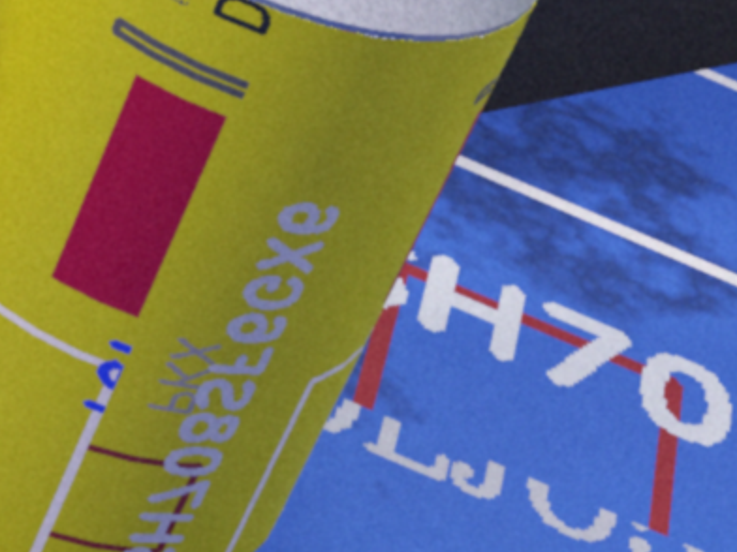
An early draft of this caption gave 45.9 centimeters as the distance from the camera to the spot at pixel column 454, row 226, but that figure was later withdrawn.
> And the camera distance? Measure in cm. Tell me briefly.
Roughly 55.4 centimeters from the viewpoint.
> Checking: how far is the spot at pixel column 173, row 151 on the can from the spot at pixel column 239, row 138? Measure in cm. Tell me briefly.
Estimated: 0.9 centimeters.
